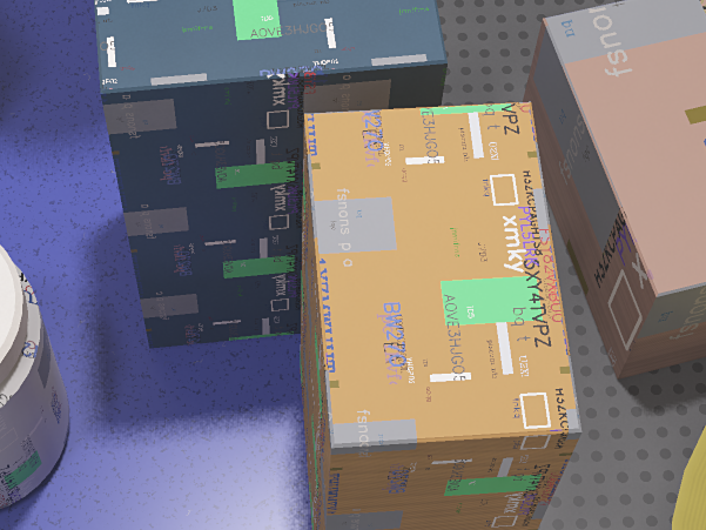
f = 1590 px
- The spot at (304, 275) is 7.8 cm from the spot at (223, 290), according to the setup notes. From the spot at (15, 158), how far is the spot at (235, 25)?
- 23.2 cm.
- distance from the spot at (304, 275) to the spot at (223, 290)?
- 7.8 cm.
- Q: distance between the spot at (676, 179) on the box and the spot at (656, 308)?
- 5.3 cm.
